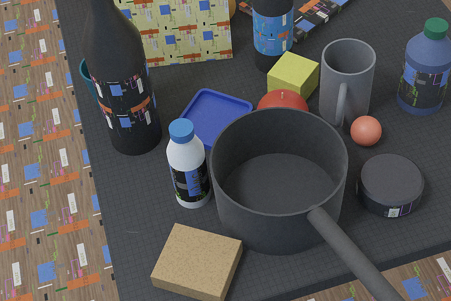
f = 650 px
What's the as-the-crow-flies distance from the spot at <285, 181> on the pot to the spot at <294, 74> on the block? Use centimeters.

16.7

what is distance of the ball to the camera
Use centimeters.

89.4

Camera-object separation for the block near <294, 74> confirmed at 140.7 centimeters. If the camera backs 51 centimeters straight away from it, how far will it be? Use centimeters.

191.7

